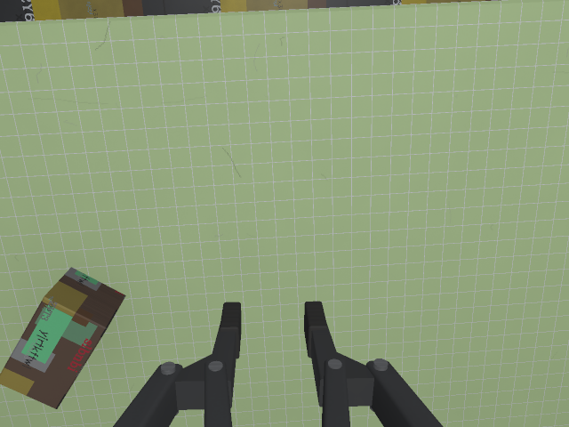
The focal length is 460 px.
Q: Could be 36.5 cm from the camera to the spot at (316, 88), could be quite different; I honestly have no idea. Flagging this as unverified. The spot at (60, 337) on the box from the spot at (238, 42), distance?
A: 19.3 cm
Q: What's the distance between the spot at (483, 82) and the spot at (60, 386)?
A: 30.5 cm
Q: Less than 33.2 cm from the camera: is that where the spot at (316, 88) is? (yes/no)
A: yes
